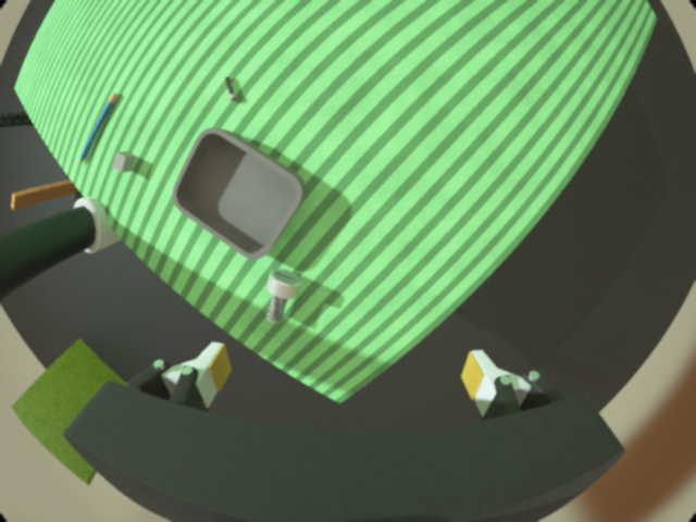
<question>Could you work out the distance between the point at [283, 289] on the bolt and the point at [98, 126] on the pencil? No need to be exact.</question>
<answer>0.38 metres</answer>
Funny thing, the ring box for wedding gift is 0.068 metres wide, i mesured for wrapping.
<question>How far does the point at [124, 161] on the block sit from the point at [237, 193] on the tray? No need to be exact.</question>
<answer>0.17 metres</answer>
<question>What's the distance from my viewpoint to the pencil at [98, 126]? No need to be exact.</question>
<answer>0.23 metres</answer>
